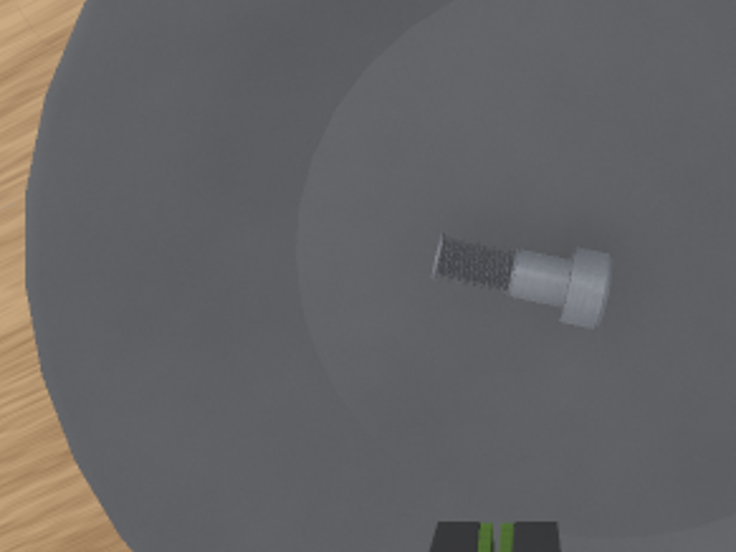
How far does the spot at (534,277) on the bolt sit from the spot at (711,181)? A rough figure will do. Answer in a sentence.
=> That's roughly 4 cm.
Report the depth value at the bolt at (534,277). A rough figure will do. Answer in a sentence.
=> That's 29 cm.
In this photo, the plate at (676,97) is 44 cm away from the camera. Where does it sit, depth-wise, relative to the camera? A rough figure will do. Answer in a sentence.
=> I'll go with the given 44 cm.
